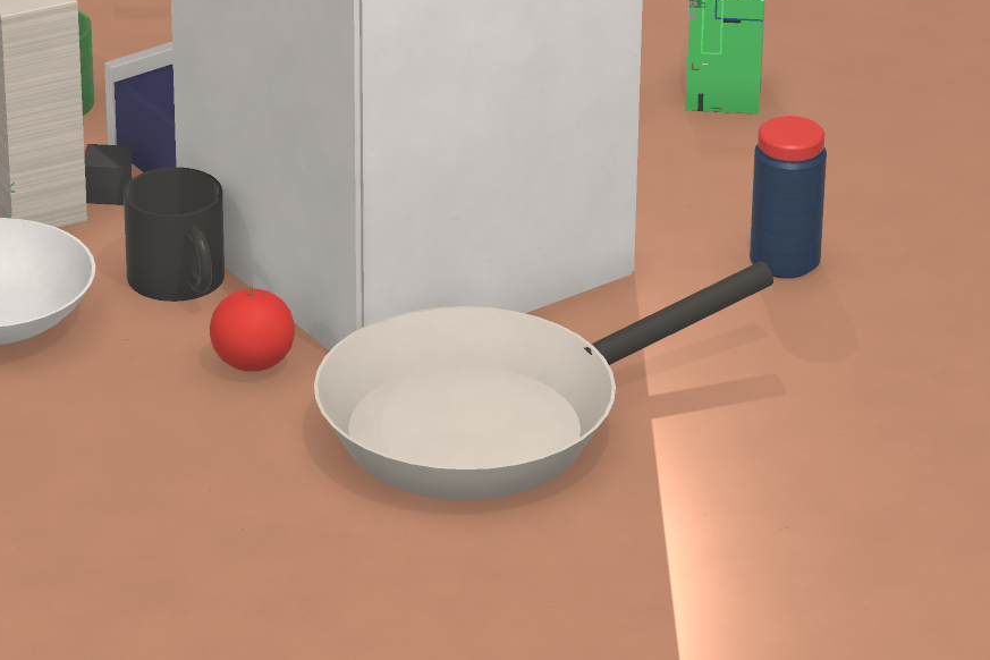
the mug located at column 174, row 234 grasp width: 0.08 m
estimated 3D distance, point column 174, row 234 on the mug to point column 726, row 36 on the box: 0.58 m
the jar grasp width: 0.06 m
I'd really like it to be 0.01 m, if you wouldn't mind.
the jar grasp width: 0.06 m
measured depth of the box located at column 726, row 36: 3.87 m
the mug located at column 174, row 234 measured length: 0.12 m
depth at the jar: 3.61 m
